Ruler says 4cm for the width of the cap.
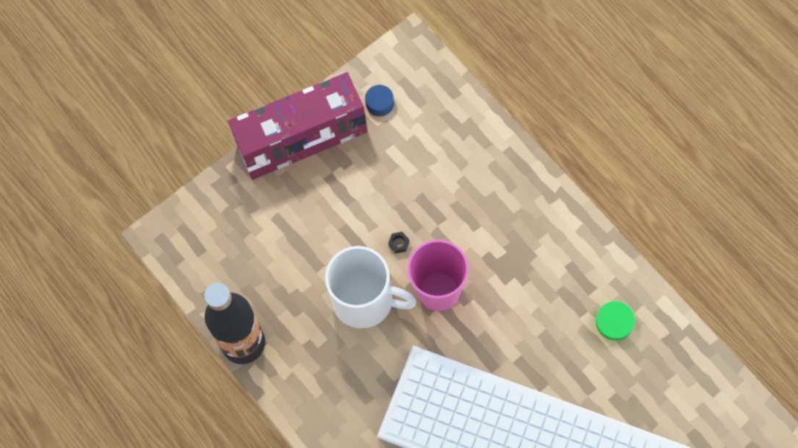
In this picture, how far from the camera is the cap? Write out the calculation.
Real size = 4.0 cm (from the question)
Endpoints: (596, 321), (634, 321)
Size in pixels = 634 - 596 = 38 px
Focal length ≈ 1510 px
Depth = focal length · real size / size in pixels = 1510 · 4.0 / 38 = 158.9 cm
